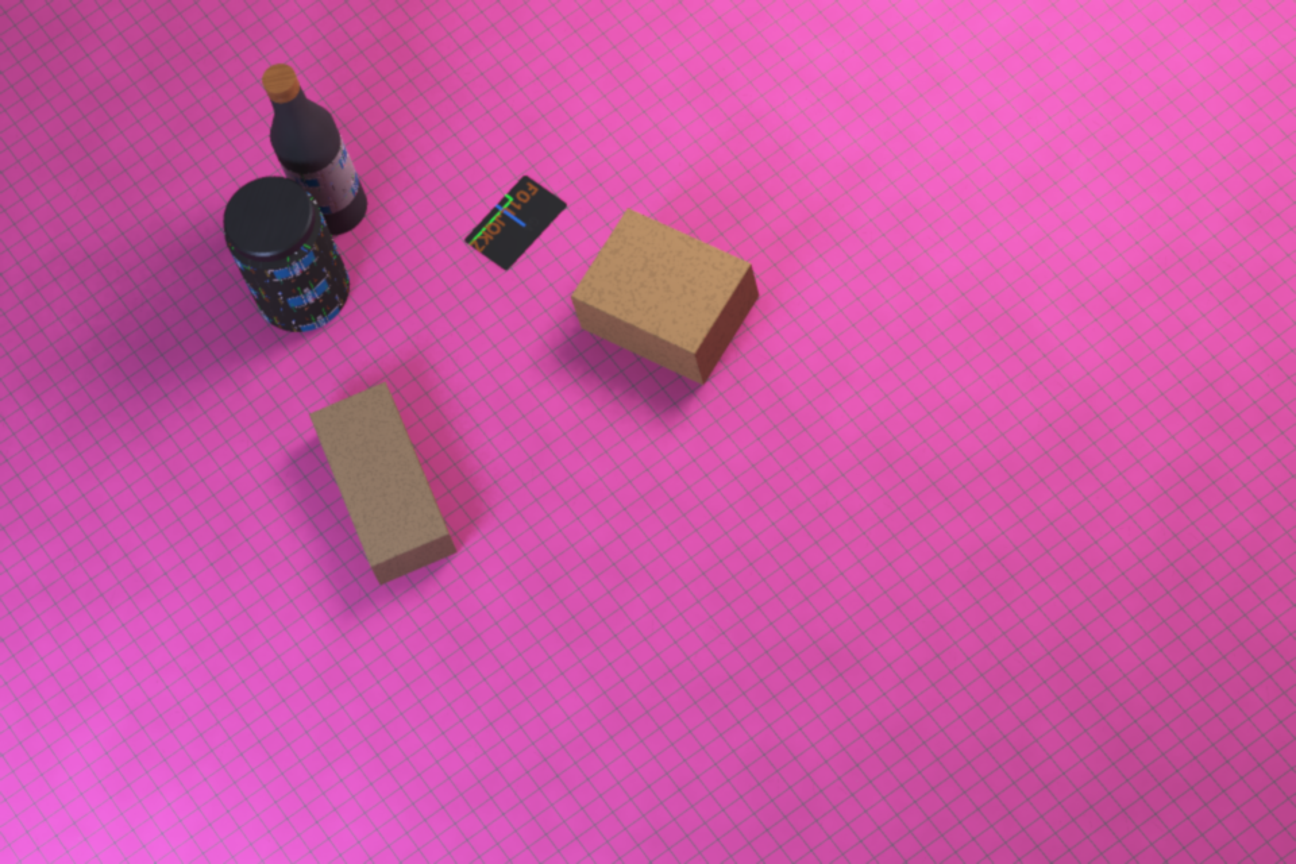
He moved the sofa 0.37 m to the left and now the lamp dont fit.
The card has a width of 0.05 m.
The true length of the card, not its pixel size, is 0.08 m.
